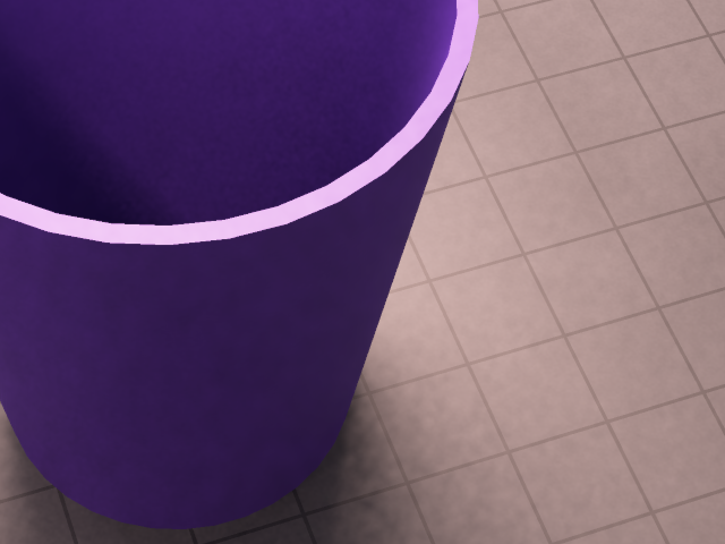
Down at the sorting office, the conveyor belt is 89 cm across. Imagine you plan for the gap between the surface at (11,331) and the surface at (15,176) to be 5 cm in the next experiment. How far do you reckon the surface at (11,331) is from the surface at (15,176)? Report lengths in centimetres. That's roughly 5.7 centimeters.
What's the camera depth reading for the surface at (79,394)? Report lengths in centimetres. Roughly 31.2 centimeters from the viewpoint.
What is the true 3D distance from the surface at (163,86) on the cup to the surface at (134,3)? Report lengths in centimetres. I get 2 centimeters.
